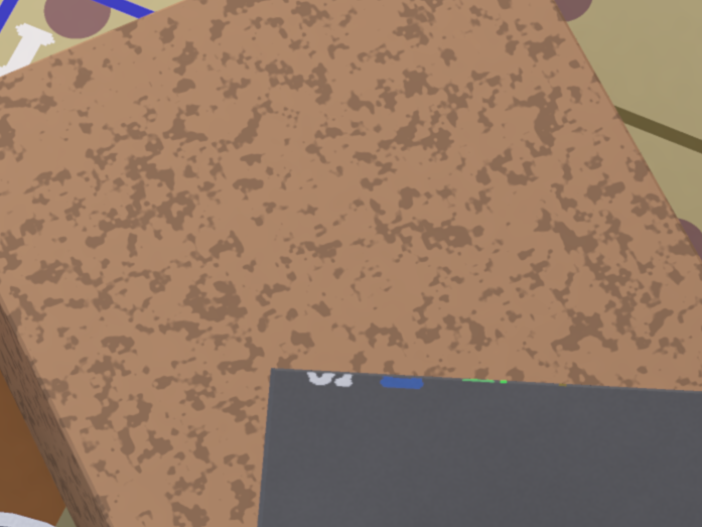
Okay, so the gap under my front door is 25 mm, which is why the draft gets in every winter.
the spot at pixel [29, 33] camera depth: 1088 mm
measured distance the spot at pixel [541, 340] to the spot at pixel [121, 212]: 95 mm
